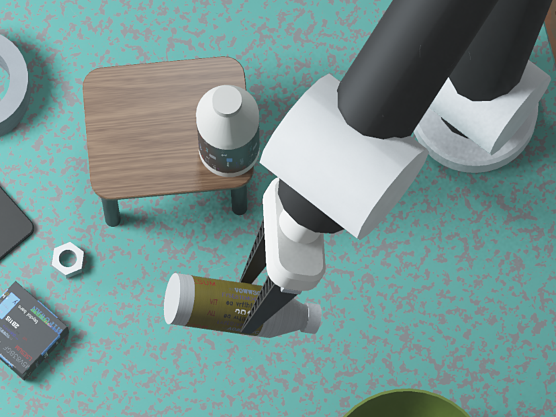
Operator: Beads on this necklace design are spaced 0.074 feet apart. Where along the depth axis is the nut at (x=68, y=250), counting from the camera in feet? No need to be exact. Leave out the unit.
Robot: 12
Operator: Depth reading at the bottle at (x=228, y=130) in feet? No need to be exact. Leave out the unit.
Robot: 12
